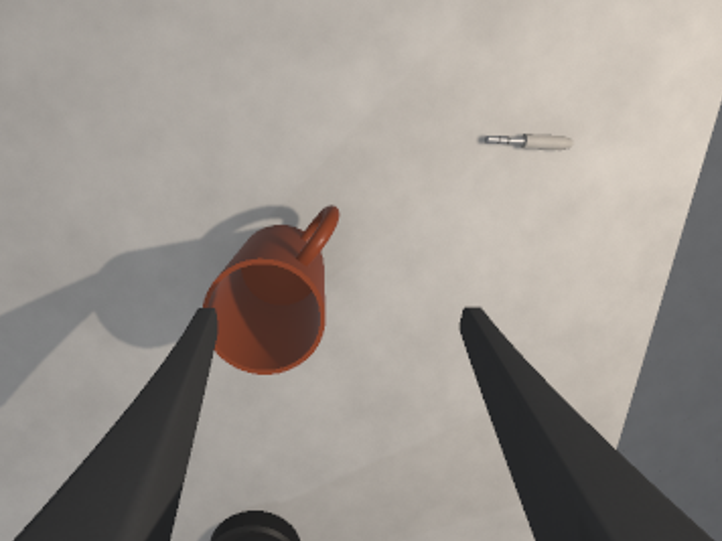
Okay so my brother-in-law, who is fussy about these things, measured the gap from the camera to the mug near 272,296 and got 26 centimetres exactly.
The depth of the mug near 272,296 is 26 centimetres.
